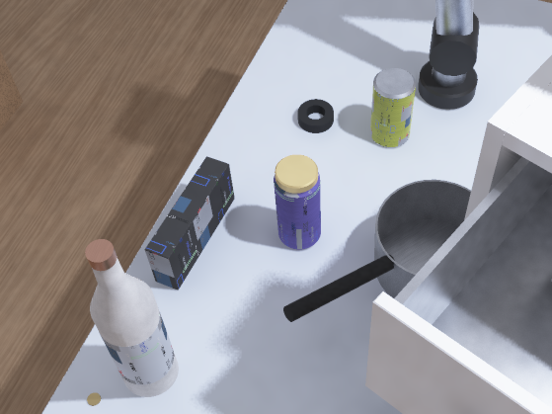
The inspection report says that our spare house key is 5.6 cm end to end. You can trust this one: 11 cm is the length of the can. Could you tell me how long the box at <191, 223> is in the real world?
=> 17.1 cm
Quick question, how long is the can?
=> 11 cm
